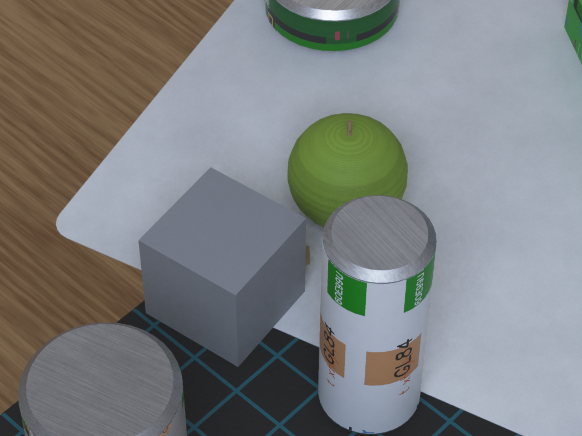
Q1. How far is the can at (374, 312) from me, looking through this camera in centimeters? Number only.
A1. 79.4

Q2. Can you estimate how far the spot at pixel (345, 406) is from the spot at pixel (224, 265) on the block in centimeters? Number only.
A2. 9.4

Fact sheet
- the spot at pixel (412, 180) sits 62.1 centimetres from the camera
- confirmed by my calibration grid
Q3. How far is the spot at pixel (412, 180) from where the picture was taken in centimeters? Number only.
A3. 62.1

